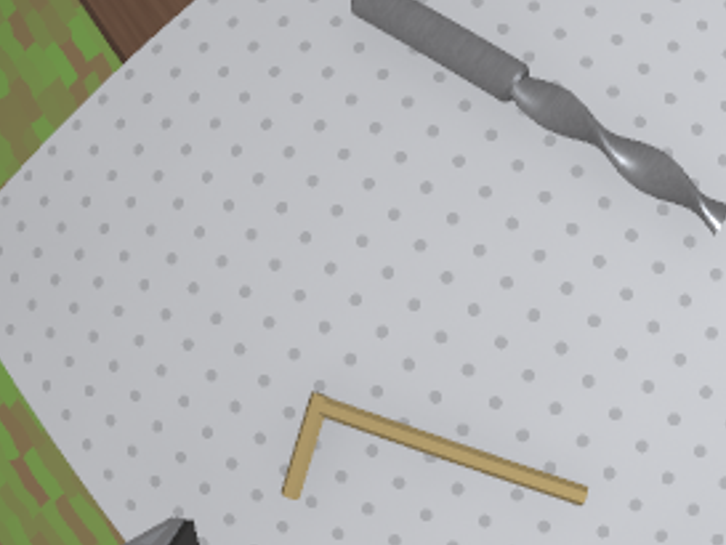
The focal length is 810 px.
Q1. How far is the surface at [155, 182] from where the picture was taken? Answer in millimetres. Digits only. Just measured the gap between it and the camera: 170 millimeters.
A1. 170

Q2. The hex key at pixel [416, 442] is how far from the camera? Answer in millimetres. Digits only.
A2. 149

